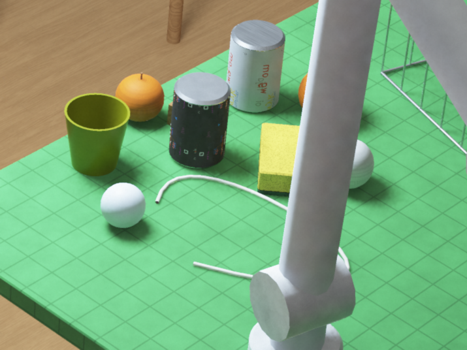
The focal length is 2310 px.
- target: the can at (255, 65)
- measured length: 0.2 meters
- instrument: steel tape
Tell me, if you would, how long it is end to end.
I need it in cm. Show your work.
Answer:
Physical size = 20.0 cm (your figure)
Answer: 20.0 cm
